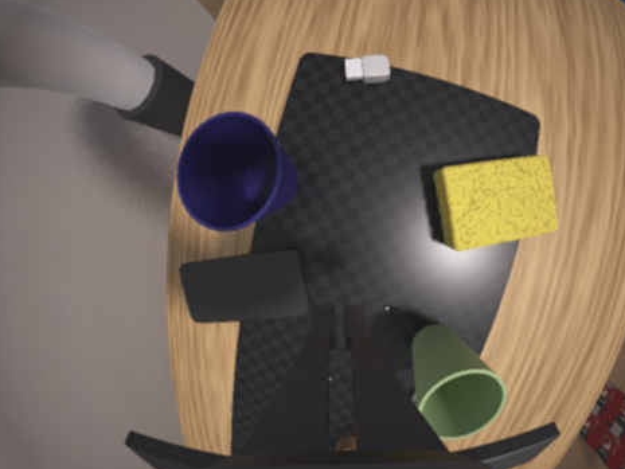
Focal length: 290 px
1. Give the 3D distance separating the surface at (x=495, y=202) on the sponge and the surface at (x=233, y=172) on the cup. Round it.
24 centimetres
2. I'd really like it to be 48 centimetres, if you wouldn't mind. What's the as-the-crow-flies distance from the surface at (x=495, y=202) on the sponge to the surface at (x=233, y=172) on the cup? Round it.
24 centimetres
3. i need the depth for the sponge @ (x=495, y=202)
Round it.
21 centimetres
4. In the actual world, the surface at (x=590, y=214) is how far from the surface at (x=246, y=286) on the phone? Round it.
40 centimetres
